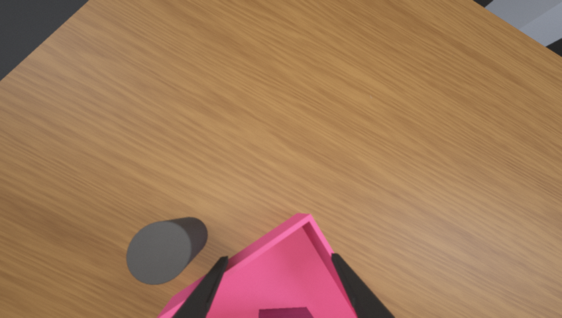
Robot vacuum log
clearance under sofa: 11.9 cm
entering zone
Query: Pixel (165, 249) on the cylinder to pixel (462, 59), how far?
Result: 36 cm or so.
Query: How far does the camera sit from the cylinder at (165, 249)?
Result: Depth: 10.6 cm.
